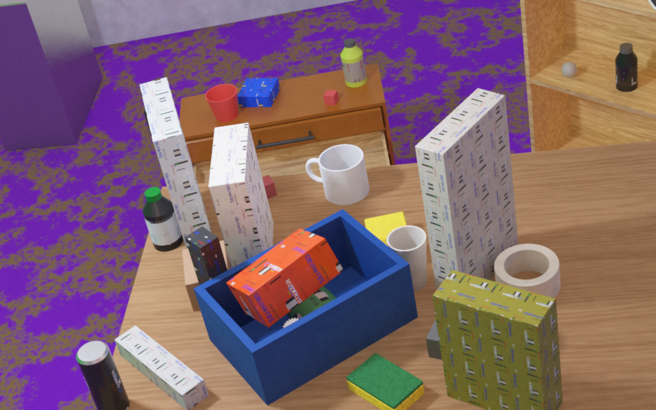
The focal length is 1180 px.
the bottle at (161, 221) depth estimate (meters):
2.21
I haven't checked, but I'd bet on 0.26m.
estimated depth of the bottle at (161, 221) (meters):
2.21
